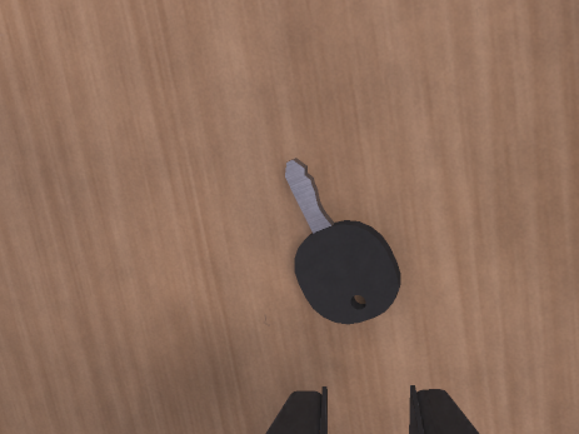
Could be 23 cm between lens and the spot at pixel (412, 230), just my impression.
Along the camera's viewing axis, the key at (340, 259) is 17.8 cm out.
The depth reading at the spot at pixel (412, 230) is 17.2 cm.
